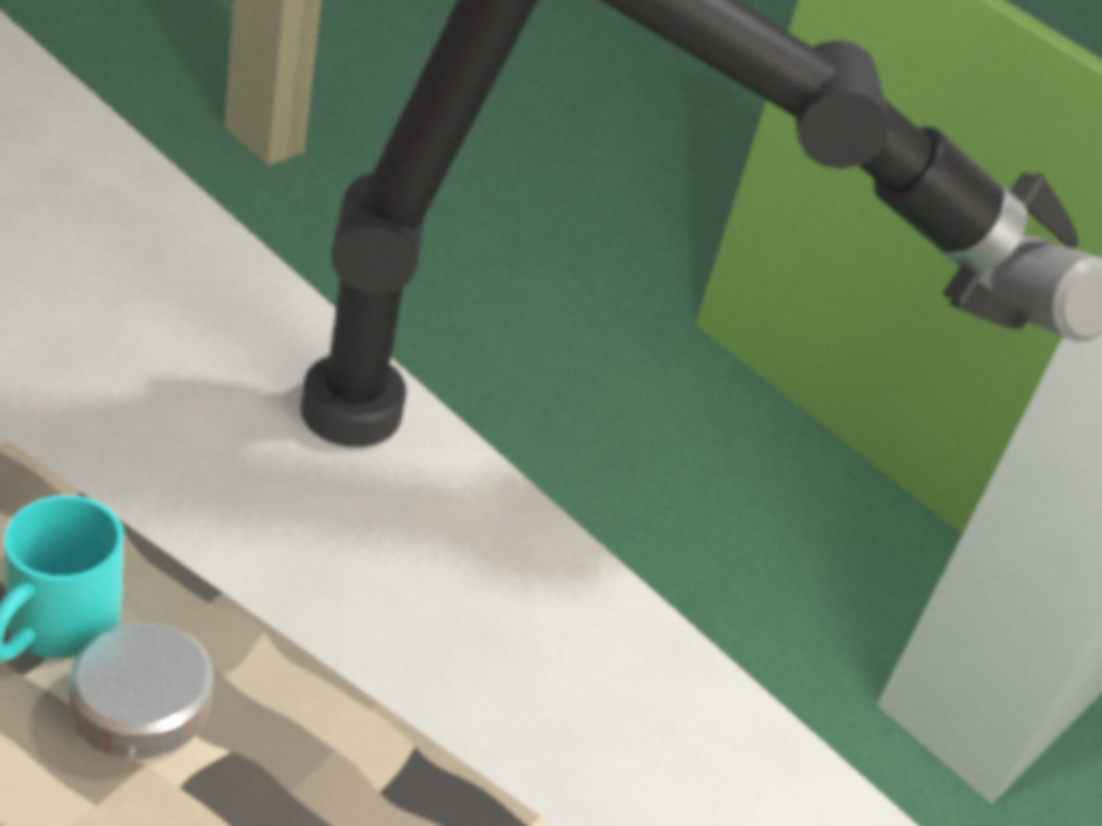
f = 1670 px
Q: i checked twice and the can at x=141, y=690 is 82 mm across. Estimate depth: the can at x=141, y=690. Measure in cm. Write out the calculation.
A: True size ≈ 8.2 cm, as given
Edge pixels: (70, 692), (210, 692)
Size in the image = 210 − 70 = 140 px
Depth = focal length × true size ÷ size in the image = 1670 × 8.2 ÷ 140 = 97.8 cm
